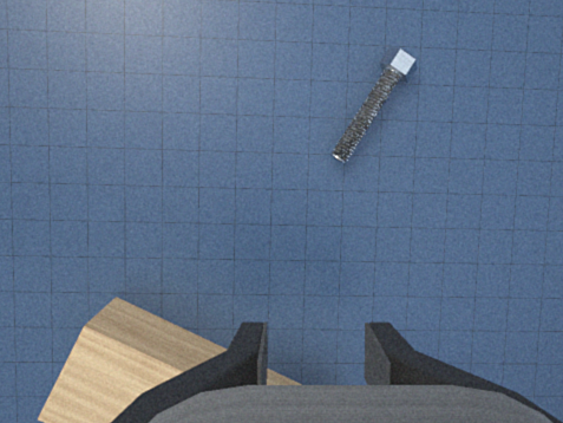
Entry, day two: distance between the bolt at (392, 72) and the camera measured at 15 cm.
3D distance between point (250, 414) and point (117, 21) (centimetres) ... 14
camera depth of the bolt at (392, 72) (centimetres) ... 15
